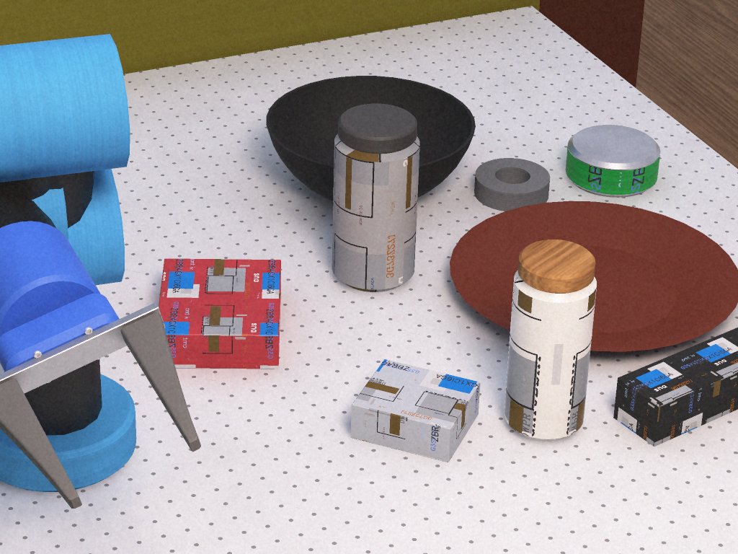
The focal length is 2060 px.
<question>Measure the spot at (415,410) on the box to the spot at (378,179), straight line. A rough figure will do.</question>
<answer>Estimated: 0.2 m.</answer>
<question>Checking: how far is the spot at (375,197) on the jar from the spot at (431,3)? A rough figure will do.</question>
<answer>Roughly 0.6 m in a straight line.</answer>
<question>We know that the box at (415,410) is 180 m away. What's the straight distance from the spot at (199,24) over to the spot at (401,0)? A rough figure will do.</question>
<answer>My estimate is 0.2 m.</answer>
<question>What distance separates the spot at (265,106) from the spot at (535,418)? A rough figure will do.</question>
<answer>Roughly 0.6 m in a straight line.</answer>
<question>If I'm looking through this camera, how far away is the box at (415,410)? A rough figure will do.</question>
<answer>I think there's been a mix-up: it looks like 1.5 m, not 180 m.</answer>
